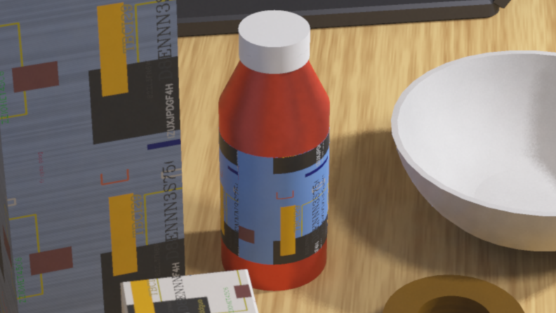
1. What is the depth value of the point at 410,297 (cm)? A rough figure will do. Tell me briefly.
Depth: 79 cm.
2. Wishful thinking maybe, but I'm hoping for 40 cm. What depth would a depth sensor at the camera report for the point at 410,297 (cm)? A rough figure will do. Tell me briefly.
Roughly 79 cm.
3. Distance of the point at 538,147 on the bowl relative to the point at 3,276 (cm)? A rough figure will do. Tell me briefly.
Roughly 28 cm in a straight line.
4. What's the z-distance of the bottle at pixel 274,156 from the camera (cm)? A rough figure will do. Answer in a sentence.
I'd say 78 cm.
